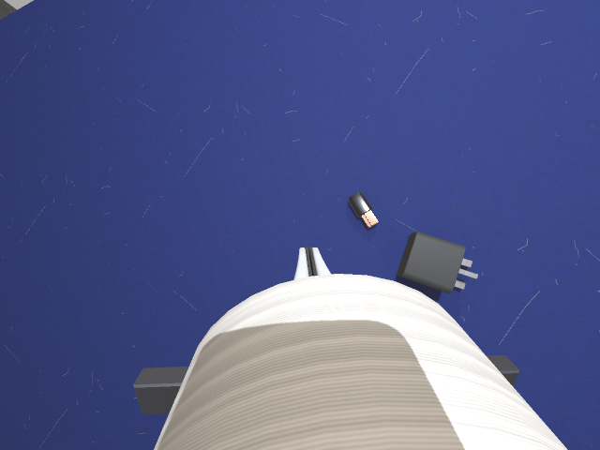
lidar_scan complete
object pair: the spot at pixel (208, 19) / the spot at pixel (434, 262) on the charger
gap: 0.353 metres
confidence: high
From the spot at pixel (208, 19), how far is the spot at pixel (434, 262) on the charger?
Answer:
0.353 metres.
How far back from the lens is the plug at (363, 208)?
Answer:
About 0.223 metres.
